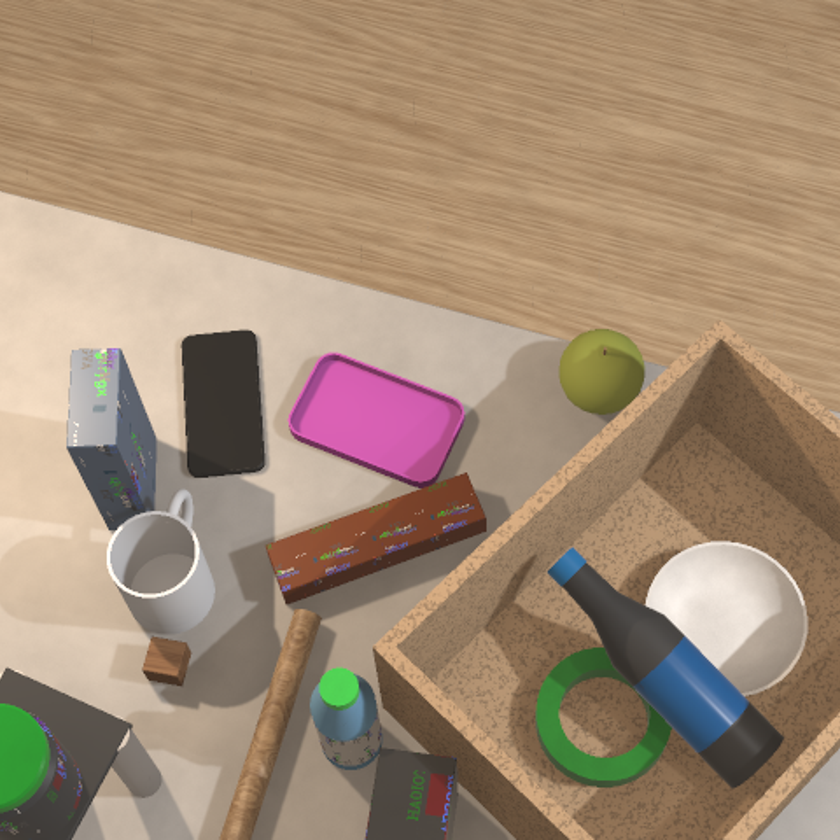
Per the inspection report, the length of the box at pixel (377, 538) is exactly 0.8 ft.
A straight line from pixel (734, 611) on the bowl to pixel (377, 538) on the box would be 1.4 ft long.
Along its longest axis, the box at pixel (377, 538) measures 0.8 ft.
